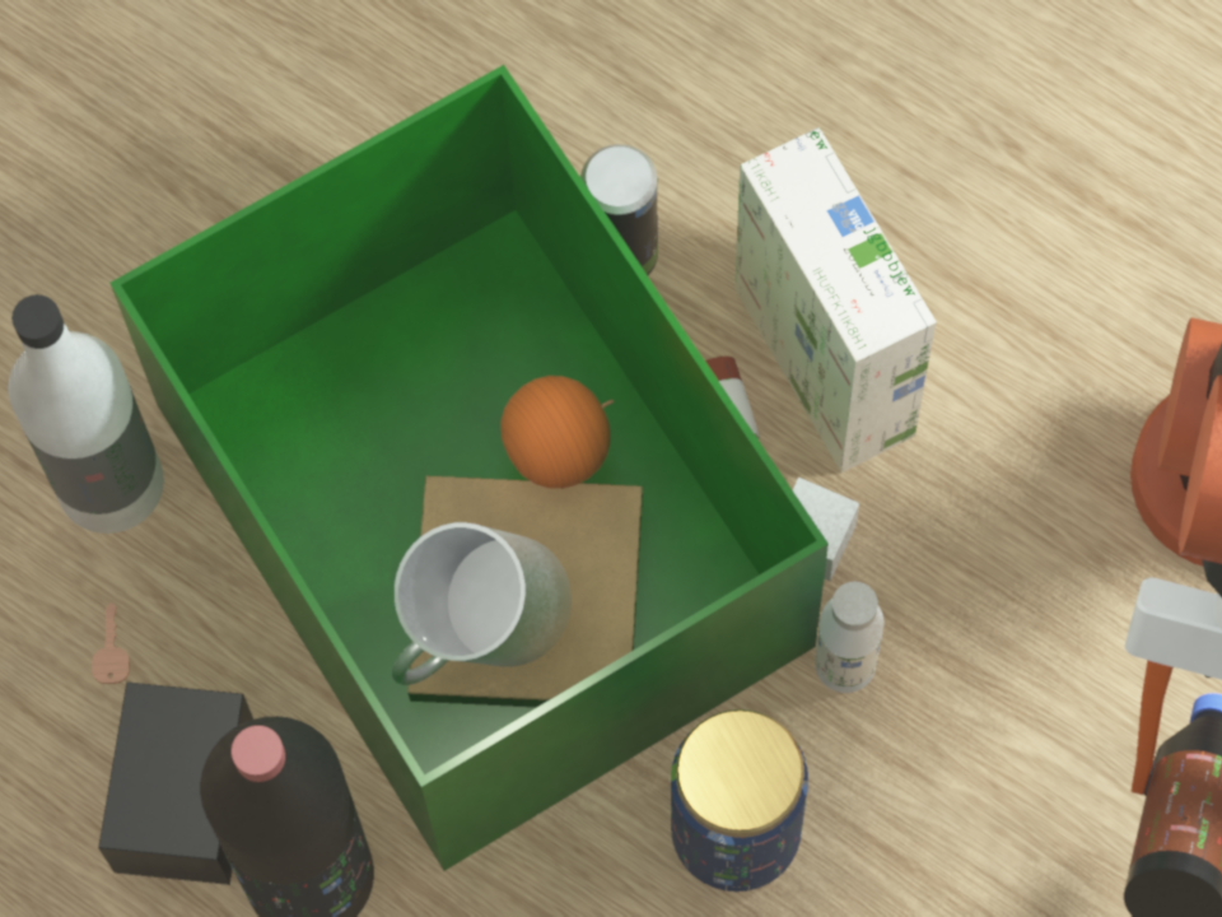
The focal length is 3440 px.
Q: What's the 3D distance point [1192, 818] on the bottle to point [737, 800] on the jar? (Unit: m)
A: 0.29 metres.
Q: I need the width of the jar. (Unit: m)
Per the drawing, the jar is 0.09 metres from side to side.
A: 0.09 metres.
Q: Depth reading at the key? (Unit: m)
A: 2.47 metres.
